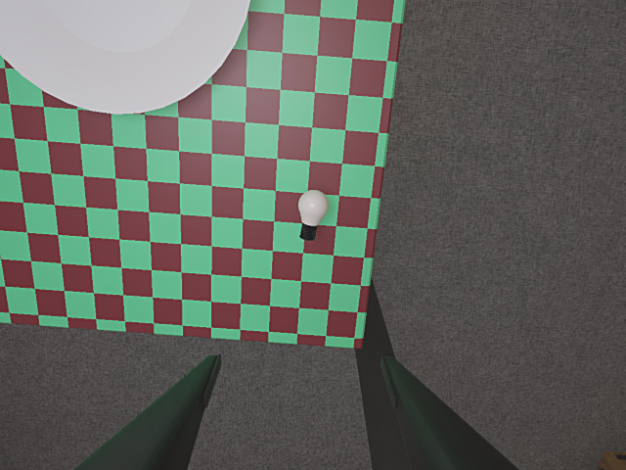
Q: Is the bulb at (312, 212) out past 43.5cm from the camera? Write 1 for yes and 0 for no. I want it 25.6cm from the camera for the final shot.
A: 0
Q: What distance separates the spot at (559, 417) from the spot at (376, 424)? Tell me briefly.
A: Roughly 115.9cm in a straight line.
